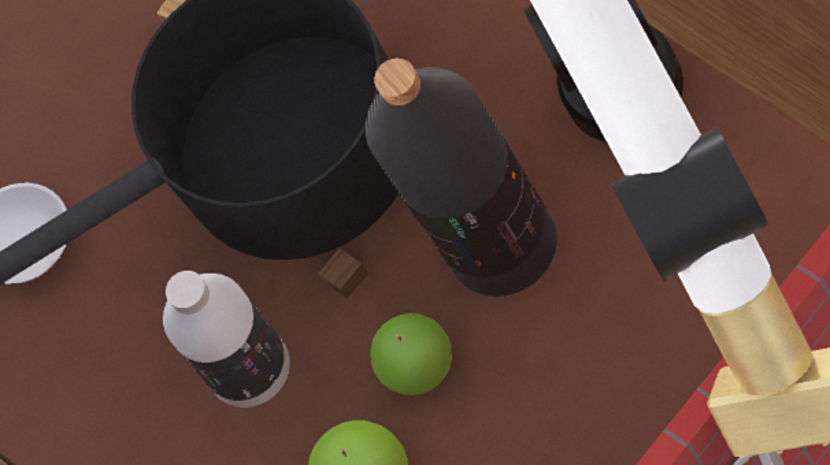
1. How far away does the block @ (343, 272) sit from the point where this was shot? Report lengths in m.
3.63
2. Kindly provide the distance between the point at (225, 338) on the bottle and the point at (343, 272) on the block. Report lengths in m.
0.14
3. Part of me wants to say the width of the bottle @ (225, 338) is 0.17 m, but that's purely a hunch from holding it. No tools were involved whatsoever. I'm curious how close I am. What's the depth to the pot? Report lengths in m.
3.72
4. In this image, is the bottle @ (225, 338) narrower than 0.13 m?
yes
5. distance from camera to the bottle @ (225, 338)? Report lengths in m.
3.52
